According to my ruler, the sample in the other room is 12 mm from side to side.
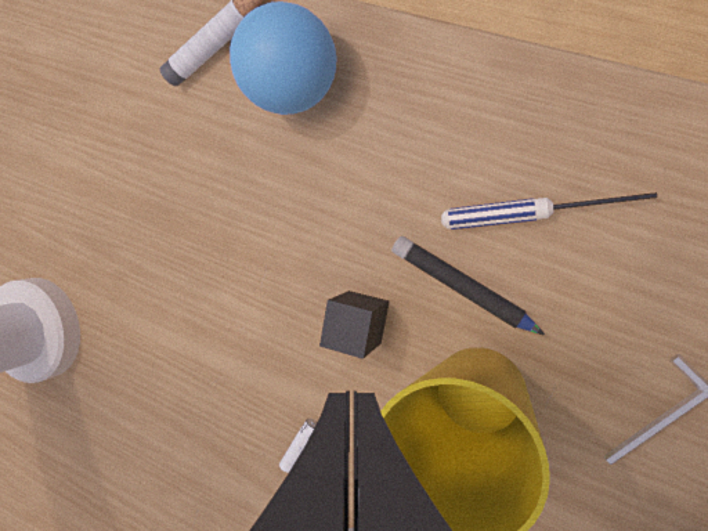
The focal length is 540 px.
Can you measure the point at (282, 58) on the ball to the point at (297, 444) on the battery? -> 264 mm.
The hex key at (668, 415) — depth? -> 317 mm.
